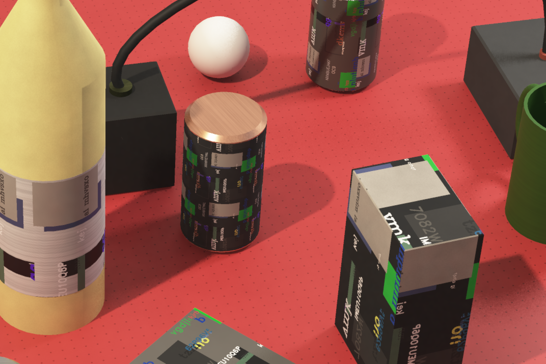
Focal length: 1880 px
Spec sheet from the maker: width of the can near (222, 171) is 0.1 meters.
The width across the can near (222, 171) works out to 0.1 meters.
